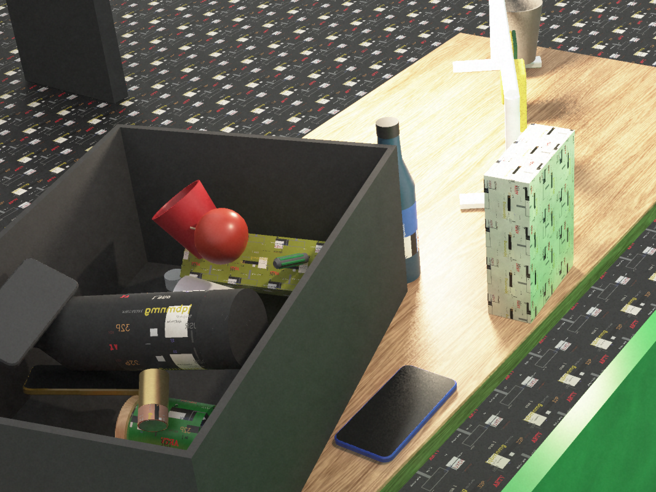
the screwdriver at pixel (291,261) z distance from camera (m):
1.511
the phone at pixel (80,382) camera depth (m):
1.404
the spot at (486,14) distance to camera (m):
4.67
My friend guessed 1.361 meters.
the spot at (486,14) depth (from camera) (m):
4.67
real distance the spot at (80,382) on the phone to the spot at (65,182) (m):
0.278
